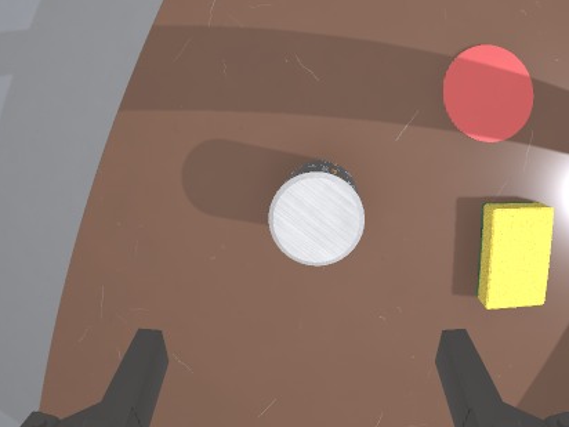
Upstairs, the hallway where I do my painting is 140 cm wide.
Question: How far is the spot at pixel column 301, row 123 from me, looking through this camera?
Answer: 44.1 cm

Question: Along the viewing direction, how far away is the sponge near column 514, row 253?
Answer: 40.7 cm

